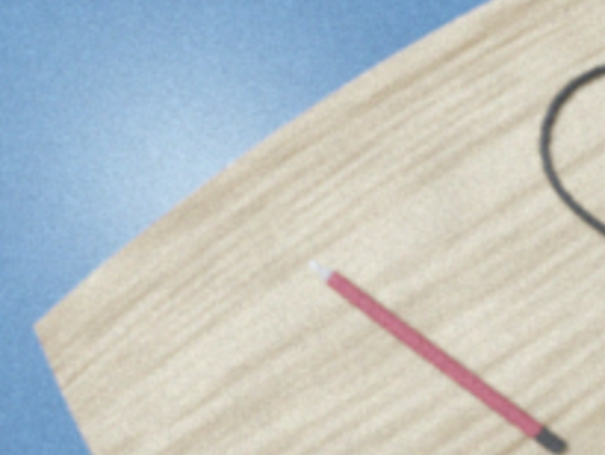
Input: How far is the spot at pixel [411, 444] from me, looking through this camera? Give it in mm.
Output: 212
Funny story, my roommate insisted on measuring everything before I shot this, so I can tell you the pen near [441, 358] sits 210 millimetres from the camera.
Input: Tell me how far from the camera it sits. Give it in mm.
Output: 210
